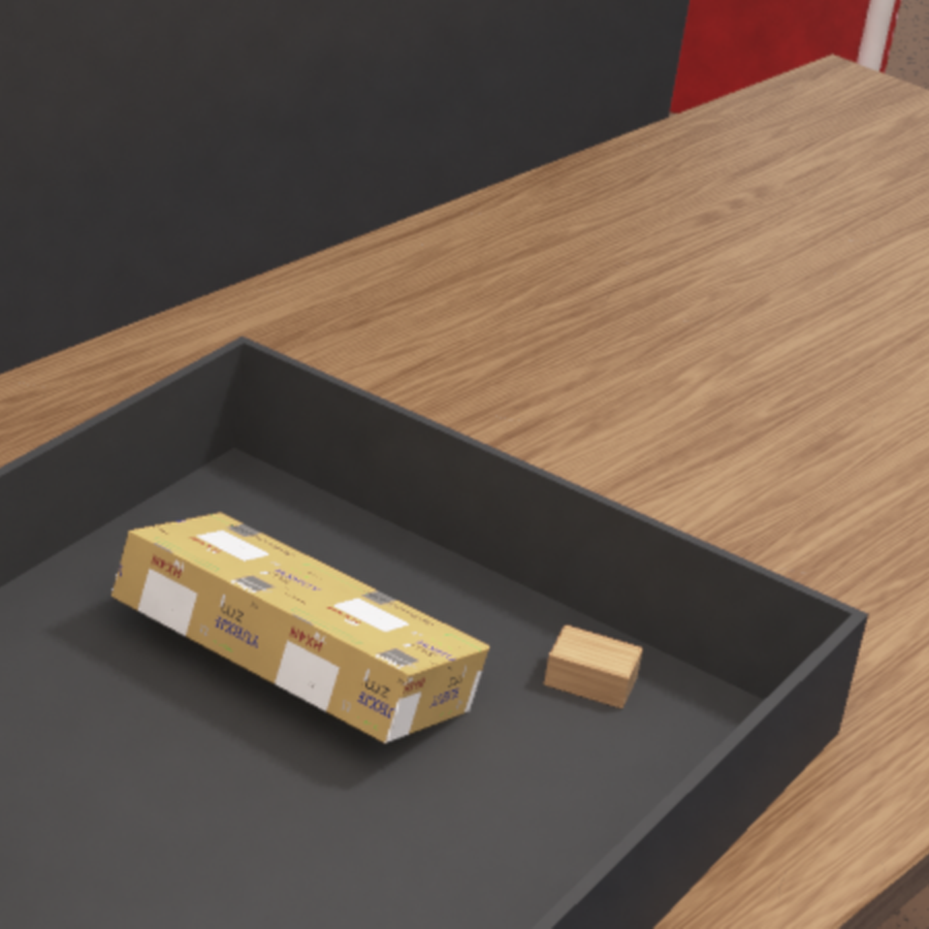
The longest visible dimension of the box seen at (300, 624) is 19.3 centimeters.
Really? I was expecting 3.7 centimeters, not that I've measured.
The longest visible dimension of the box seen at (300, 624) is 19.3 centimeters.
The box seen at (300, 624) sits 116.2 centimeters from the camera.
